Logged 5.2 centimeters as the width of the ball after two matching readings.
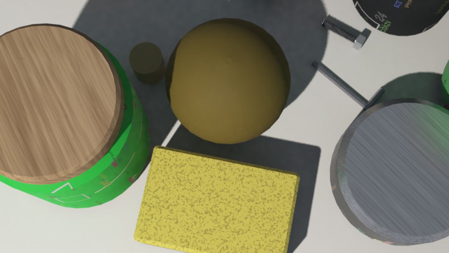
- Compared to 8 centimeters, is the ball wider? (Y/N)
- N
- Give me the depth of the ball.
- That's 24.6 centimeters.
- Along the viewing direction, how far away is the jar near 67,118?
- The depth is 22.1 centimeters.
